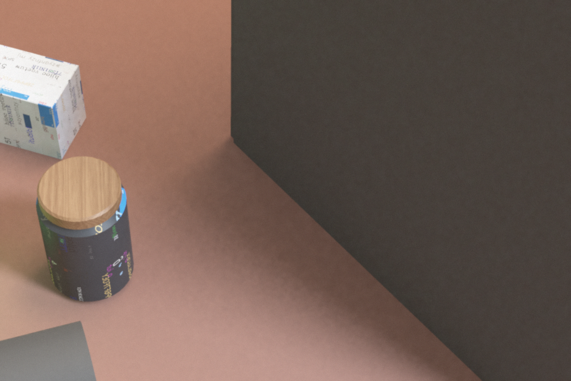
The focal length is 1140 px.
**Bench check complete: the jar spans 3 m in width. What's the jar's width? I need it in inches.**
3 m can't be right. It looks like about 3 in.

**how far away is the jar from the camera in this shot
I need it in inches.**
37.9 in

